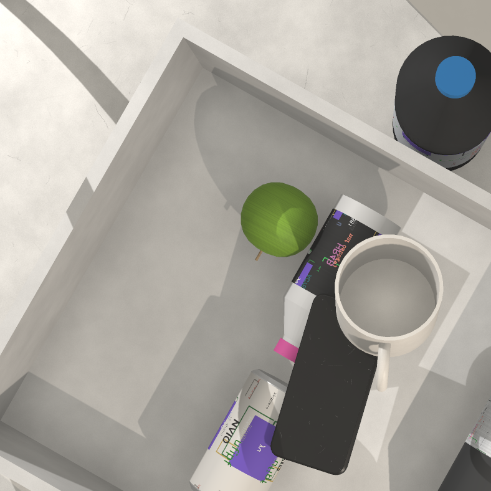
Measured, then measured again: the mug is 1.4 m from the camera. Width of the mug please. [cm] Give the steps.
Depth ≈ 140.0 cm (from the question)
Opposite edges: (338, 268), (425, 338)
Span in the image = √((425 − 338)² + (338 − 268)²) = 112 px
Focal length ≈ 1720 px
True span = depth × span in the image / focal length = 140.0 × 112 / 1720 = 9.1 cm
